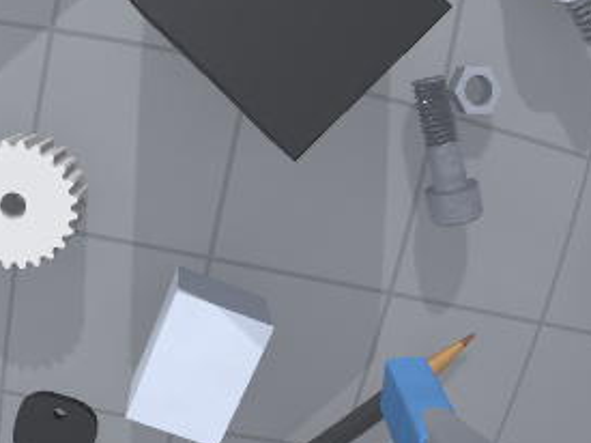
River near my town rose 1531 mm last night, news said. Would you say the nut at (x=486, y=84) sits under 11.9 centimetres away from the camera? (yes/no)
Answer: No.
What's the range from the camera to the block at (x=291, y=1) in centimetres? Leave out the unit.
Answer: 13
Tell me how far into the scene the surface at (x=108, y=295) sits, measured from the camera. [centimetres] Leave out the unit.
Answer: 18.5
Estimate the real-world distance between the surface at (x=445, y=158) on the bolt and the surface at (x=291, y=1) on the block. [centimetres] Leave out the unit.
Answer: 6.8
